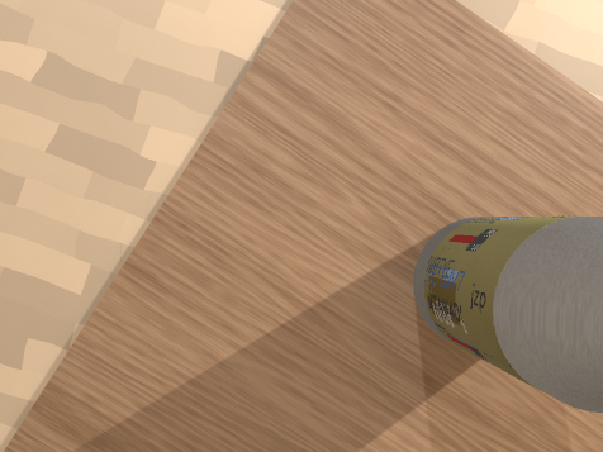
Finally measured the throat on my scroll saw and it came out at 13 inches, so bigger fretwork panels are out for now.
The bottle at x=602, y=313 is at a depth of 6.4 inches.
